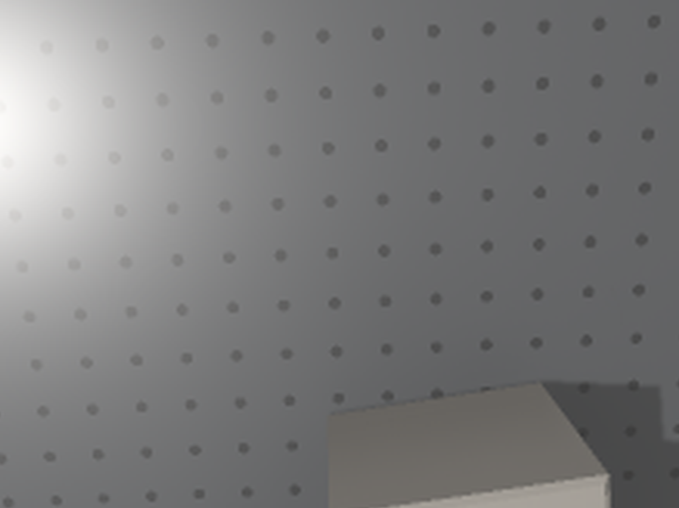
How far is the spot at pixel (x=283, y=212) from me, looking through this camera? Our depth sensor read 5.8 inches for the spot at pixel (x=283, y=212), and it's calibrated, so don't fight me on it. 5.8 inches
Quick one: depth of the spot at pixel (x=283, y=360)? 6 inches
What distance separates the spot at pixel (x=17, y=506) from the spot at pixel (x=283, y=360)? 2.4 inches
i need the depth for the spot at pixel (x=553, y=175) 5.8 inches
